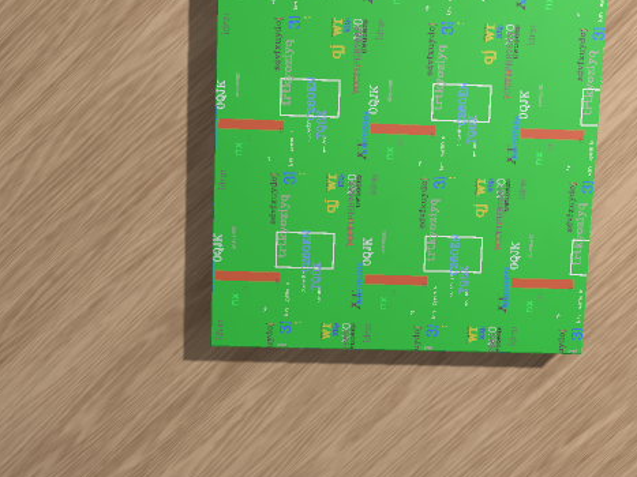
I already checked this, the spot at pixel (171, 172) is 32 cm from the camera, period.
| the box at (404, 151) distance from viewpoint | 31.2 cm |
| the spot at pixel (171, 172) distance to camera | 32 cm |
